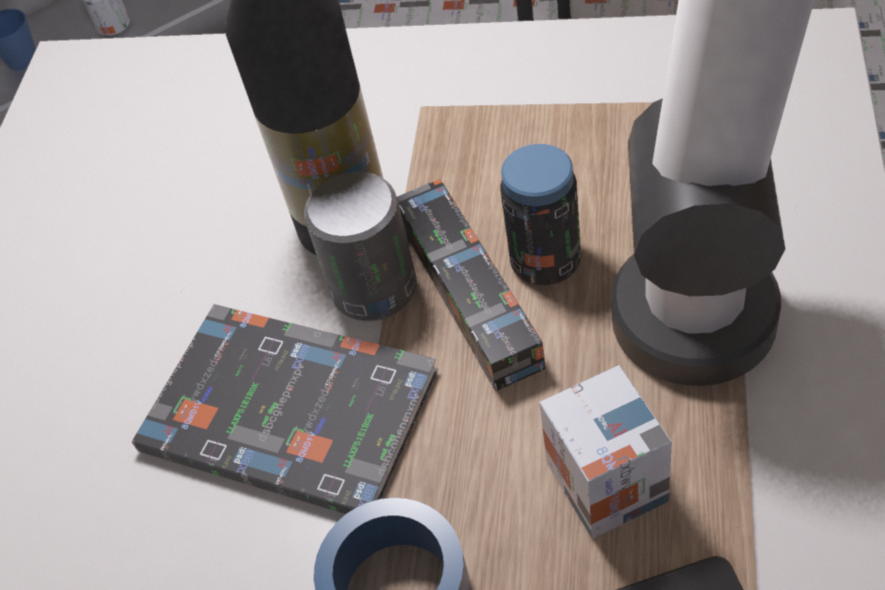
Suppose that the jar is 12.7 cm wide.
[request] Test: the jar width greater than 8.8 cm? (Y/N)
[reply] Y.
